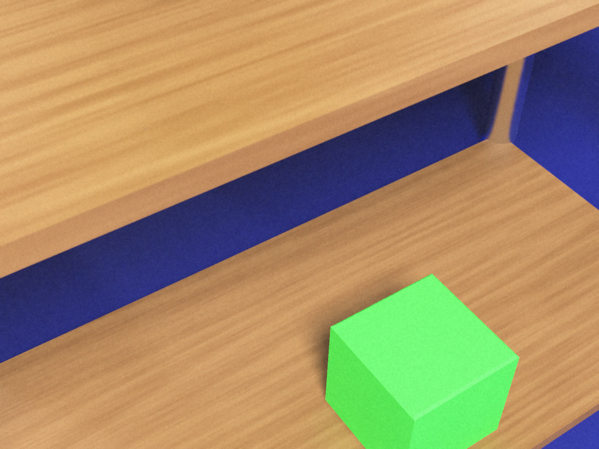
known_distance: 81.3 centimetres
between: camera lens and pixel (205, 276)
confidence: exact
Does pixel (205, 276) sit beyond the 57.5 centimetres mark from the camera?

Yes

